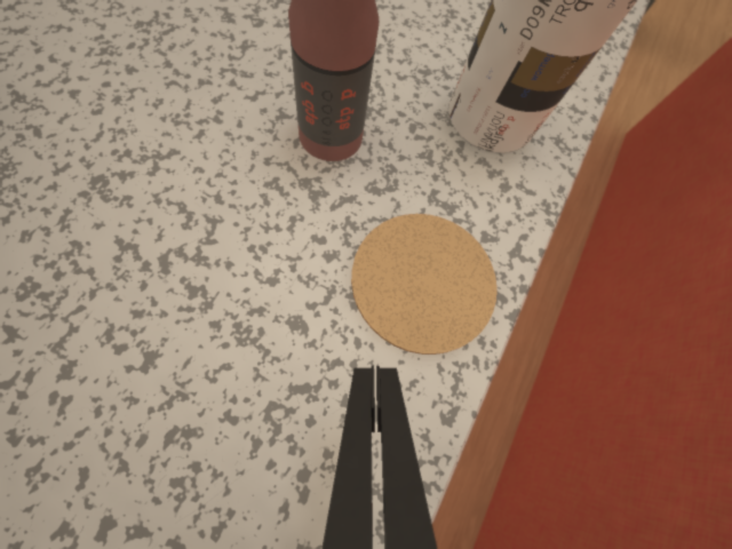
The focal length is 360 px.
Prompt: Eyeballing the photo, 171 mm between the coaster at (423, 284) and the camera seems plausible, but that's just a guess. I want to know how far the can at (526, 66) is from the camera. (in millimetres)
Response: 196 mm

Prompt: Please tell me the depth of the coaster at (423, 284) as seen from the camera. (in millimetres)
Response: 216 mm

